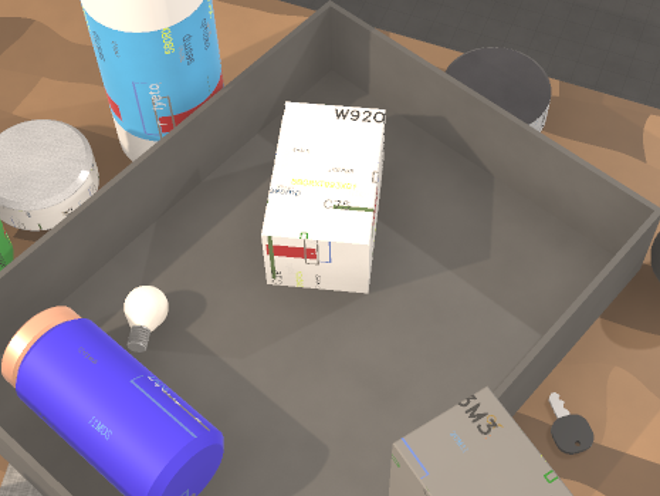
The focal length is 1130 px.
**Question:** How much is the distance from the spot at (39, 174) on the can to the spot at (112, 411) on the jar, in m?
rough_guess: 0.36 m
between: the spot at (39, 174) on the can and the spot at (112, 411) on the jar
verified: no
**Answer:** 0.227 m

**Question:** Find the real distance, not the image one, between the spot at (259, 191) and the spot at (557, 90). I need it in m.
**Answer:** 0.259 m

